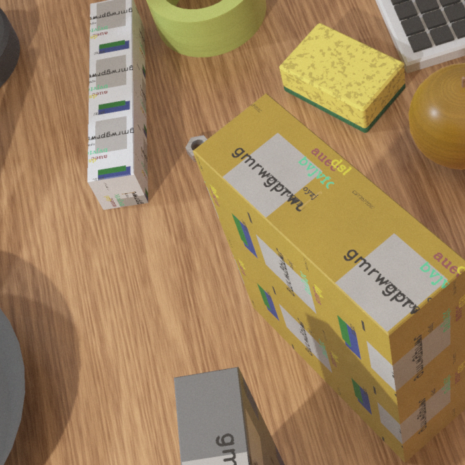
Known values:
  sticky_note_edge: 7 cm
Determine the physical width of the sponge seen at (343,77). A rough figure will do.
6 cm

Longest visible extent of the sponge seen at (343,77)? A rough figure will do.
9 cm

